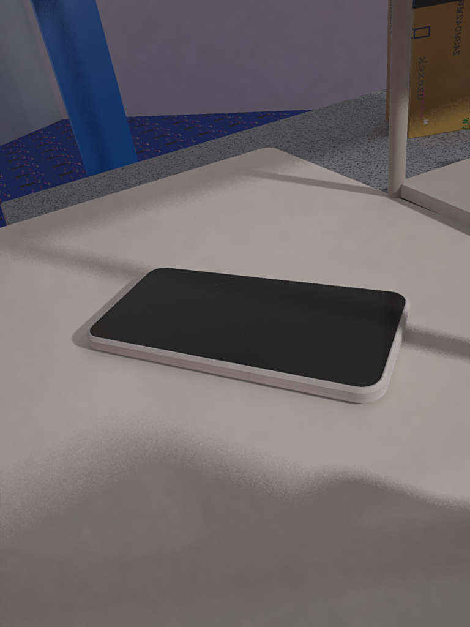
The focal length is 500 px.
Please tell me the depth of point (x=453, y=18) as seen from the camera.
In camera coordinates, point (x=453, y=18) has a depth of 39 cm.
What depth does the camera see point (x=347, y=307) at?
The distance between the lens and point (x=347, y=307) is 23.2 cm.
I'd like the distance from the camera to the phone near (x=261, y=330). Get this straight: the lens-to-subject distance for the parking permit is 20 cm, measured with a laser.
The phone near (x=261, y=330) has a depth from the camera of 22.7 cm.
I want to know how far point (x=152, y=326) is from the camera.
Relative to the camera, point (x=152, y=326) sits at a depth of 24.3 cm.
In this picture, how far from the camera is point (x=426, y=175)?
In camera coordinates, point (x=426, y=175) has a depth of 34.1 cm.
